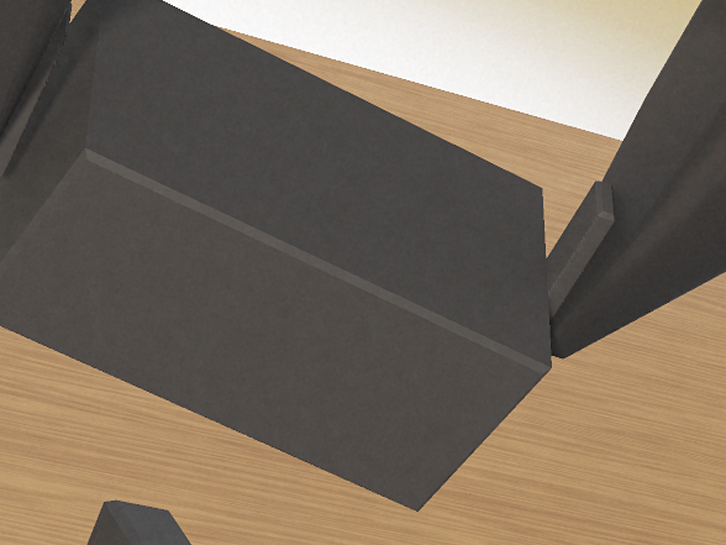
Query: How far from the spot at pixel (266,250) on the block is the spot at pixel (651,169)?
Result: It's about 0.043 metres.
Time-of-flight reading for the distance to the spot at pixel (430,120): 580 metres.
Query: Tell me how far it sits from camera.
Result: It looks closer to 5.312 metres, so I'd double-check that 580 metres.
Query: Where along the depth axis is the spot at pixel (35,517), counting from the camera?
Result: Roughly 3.053 metres.
